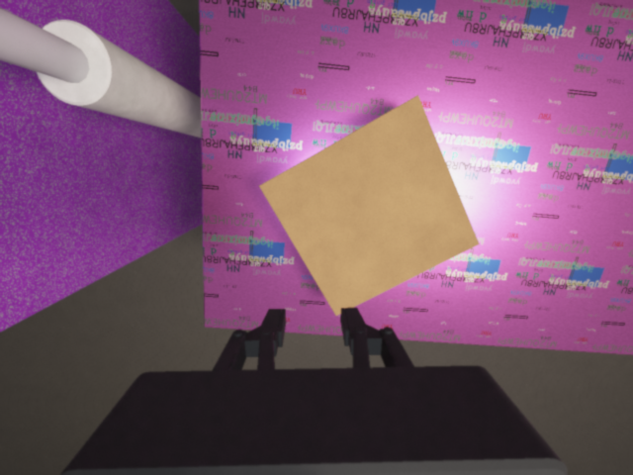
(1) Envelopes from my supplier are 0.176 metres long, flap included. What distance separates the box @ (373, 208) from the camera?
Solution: 0.335 metres
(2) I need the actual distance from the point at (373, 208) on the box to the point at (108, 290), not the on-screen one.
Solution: 1.449 metres
